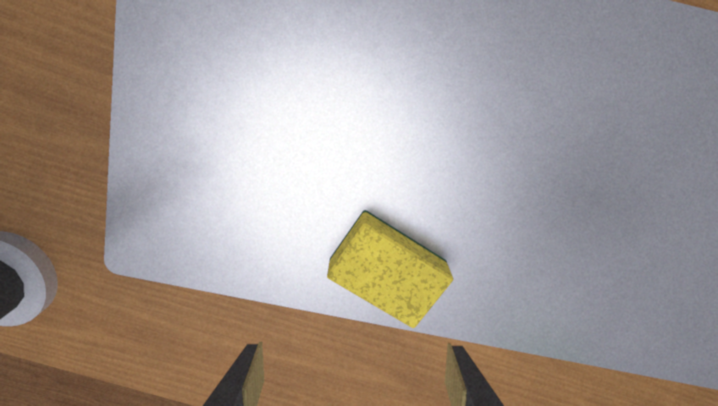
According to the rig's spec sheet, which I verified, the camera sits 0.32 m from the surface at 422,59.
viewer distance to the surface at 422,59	0.32 m
